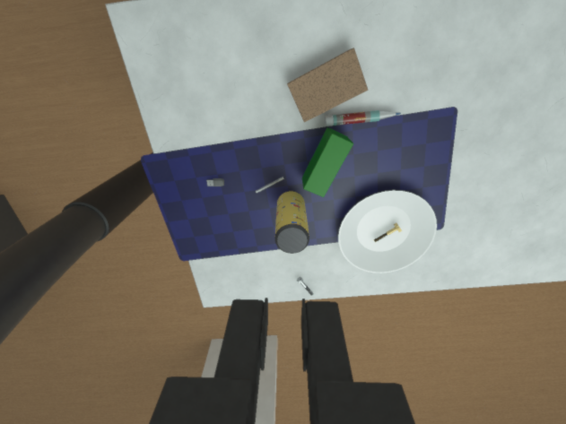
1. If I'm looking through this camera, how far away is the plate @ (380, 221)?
21.9 inches
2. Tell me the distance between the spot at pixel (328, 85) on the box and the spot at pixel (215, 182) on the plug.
10 inches
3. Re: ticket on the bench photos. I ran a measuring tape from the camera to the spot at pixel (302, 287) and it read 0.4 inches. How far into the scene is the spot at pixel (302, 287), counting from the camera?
0.4 inches can't be right. It looks like about 25.2 inches.
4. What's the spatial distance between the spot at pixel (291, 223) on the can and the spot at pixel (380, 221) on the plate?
9 inches
